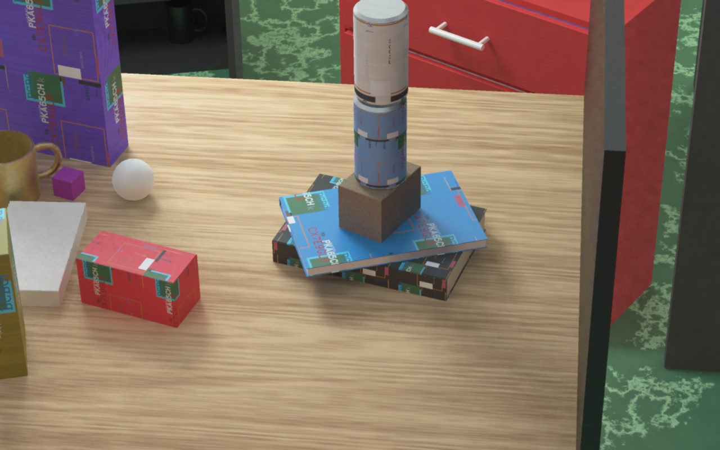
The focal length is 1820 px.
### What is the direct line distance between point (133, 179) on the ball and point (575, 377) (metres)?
0.67 m

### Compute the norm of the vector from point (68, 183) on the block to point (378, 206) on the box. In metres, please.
0.46 m

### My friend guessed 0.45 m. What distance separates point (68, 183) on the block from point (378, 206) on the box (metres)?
0.46 m

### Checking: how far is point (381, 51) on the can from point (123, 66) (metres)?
2.04 m

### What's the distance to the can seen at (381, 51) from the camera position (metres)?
2.17 m

